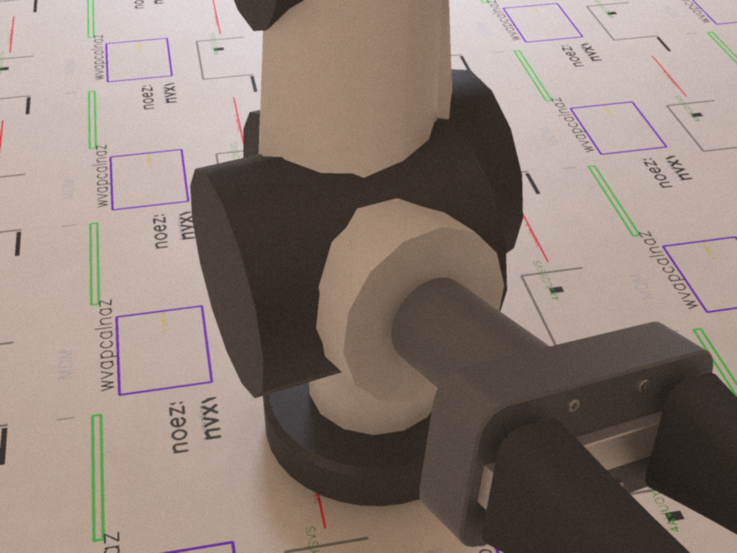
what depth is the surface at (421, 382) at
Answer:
47.4 cm
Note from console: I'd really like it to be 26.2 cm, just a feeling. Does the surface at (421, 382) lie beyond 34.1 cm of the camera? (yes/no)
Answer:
Yes
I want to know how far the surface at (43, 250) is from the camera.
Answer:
83.6 cm
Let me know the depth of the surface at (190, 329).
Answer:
76.8 cm
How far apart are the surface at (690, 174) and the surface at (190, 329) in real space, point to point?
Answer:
45.3 cm
